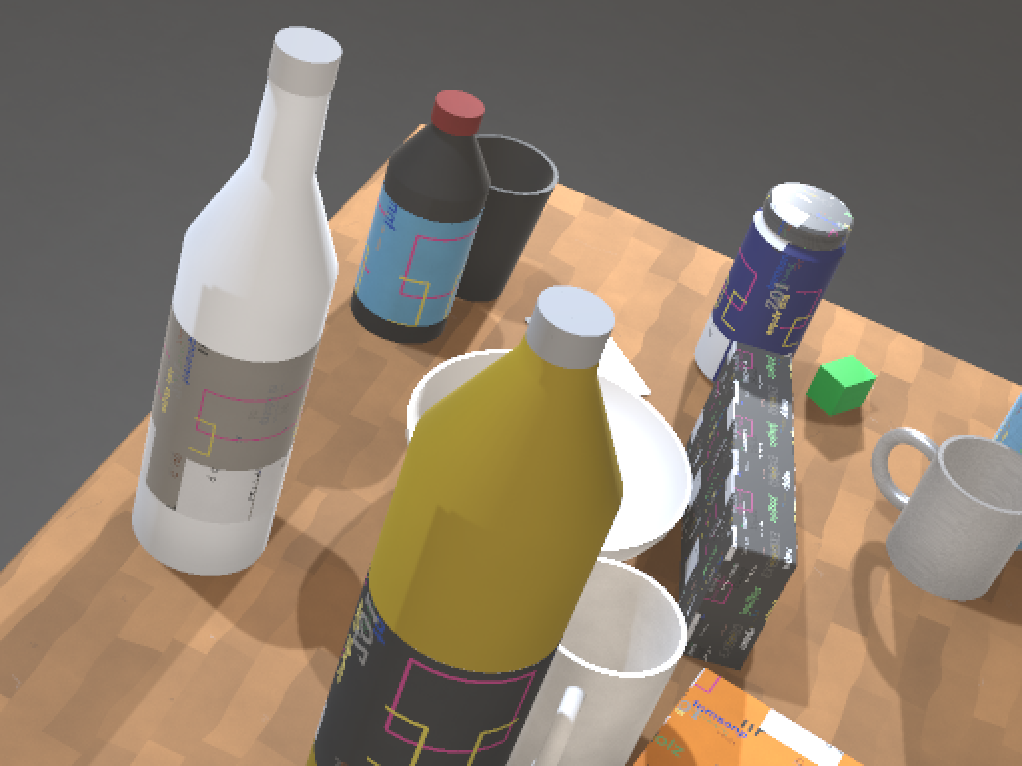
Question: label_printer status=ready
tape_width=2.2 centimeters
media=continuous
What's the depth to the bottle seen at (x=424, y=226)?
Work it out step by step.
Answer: True size ≈ 6.3 cm
Endpoints: (378, 201), (475, 231)
Size in pixels = √((475 - 378)² + (231 - 201)²) = 102 px
Focal length ≈ 1780 px
Distance = focal length · true size / size in pixels = 1780 · 6.3 / 102 = 109.9 cm
